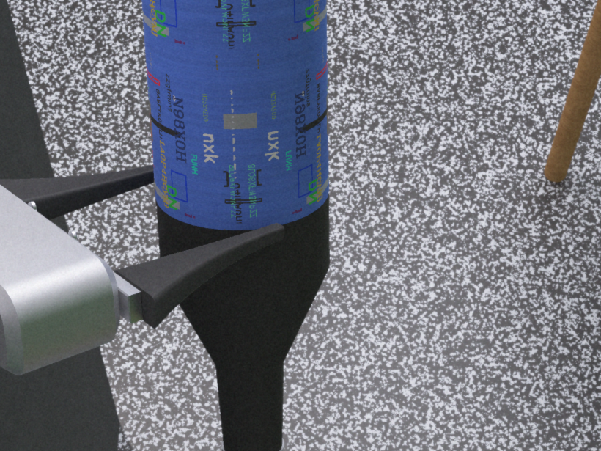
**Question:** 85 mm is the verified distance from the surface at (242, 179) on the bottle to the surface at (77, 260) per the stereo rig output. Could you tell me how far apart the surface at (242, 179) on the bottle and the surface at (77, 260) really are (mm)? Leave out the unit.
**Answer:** 85

